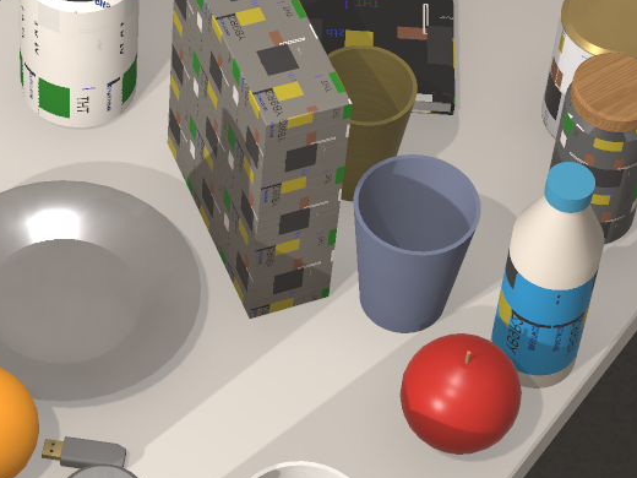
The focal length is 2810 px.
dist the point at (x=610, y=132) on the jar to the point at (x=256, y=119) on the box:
0.25 meters
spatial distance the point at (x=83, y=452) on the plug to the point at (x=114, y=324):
0.11 meters
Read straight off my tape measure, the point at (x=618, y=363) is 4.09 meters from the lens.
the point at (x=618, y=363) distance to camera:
4.09 meters
